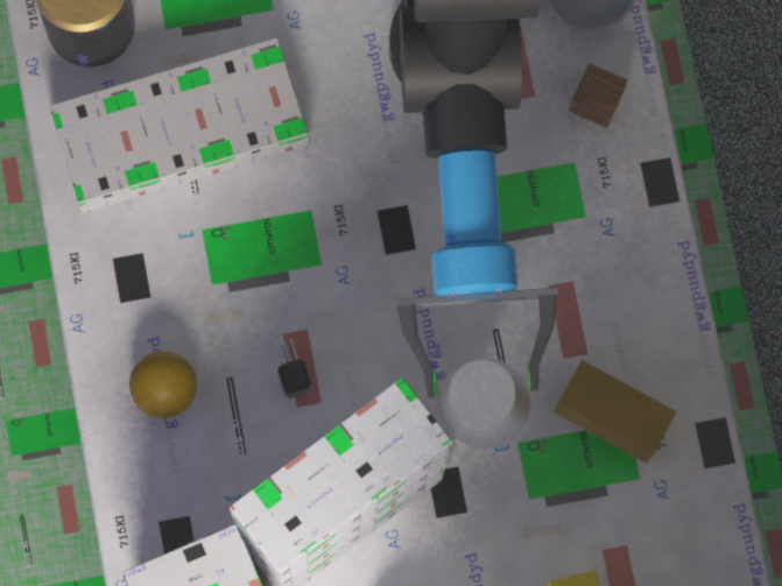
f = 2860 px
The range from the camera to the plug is 7.5 ft.
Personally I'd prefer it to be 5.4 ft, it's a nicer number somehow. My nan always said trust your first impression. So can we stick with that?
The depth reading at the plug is 7.5 ft.
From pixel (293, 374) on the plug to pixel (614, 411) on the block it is 0.8 ft.
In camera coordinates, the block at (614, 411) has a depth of 7.4 ft.
